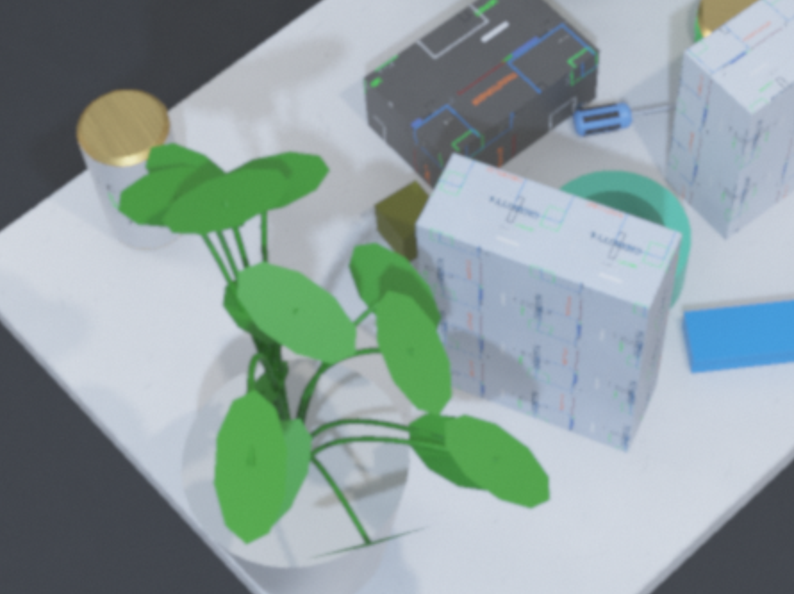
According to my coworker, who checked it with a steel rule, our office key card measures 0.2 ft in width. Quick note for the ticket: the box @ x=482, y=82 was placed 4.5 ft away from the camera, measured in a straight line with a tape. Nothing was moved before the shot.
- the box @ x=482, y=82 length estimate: 0.5 ft.
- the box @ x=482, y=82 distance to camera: 4.5 ft.
